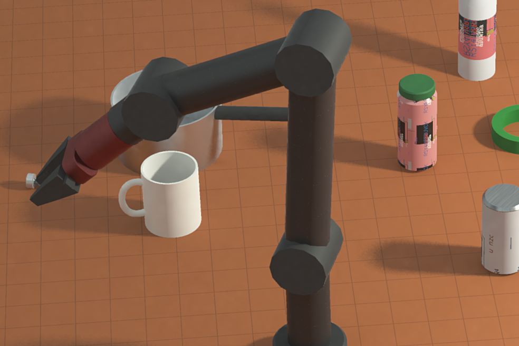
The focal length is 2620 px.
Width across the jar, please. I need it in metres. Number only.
0.06
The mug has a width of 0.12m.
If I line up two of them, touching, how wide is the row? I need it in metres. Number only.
0.24
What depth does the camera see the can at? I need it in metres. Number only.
3.76
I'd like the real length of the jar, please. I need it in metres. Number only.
0.15
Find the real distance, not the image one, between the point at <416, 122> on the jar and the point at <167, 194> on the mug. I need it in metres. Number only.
0.4
